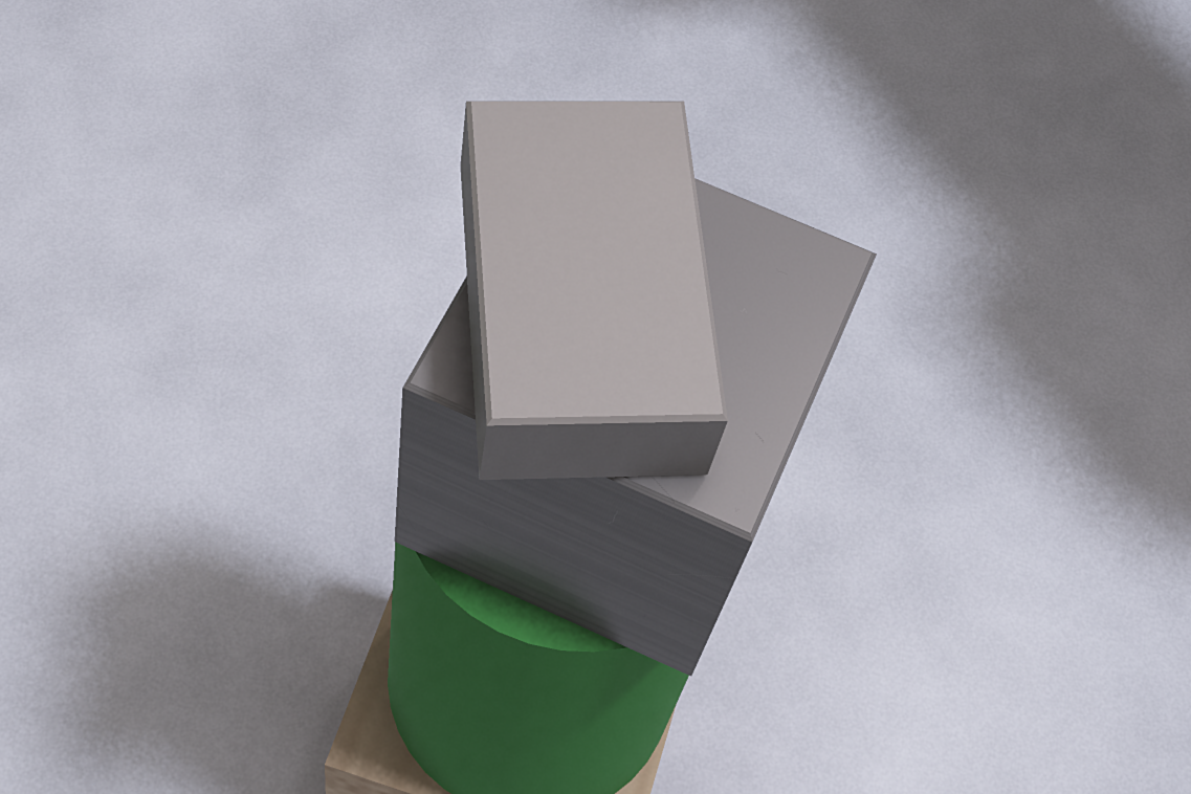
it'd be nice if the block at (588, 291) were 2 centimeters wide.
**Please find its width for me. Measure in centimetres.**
2.5 cm

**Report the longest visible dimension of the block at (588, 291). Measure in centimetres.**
4.2 cm

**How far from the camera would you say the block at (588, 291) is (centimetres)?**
19 cm

